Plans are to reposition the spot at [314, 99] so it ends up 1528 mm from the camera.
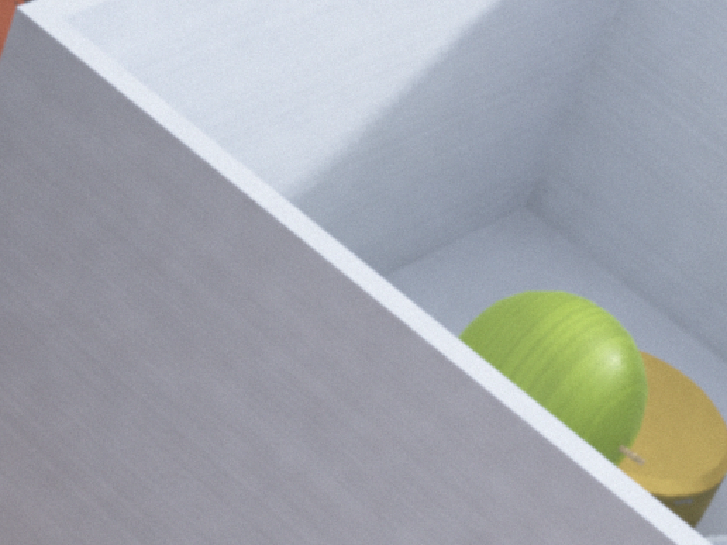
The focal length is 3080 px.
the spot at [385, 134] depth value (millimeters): 1165
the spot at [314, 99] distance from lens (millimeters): 1098
